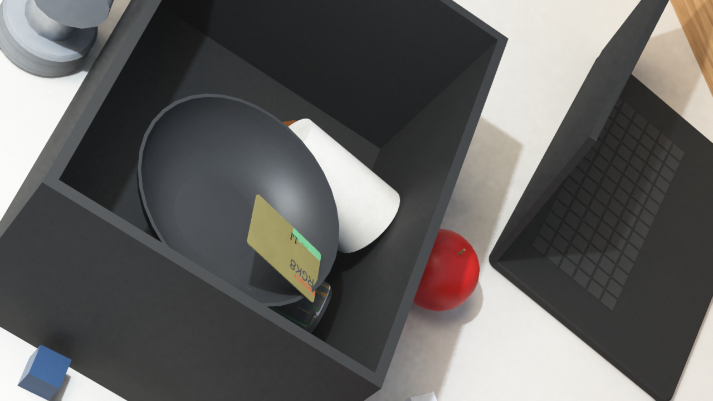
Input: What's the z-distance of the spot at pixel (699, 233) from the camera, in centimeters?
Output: 179
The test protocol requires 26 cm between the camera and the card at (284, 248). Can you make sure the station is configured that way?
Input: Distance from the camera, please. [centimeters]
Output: 130
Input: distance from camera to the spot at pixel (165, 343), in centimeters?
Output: 127
